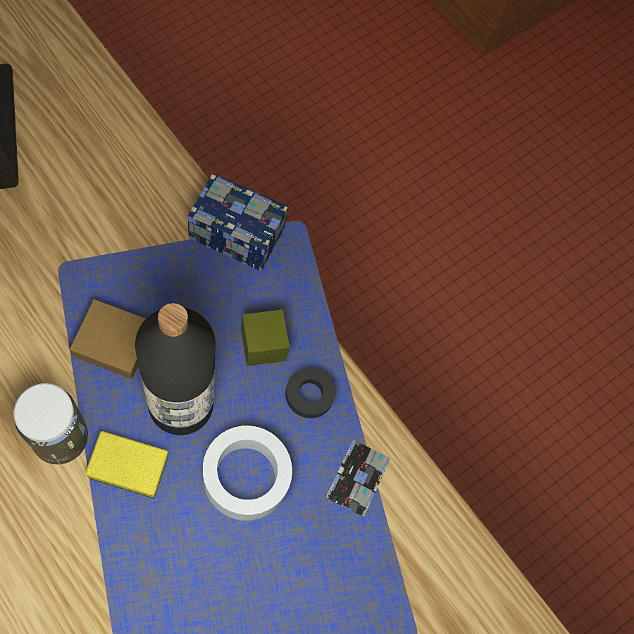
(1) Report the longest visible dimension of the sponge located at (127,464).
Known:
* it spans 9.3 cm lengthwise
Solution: 9.3 cm
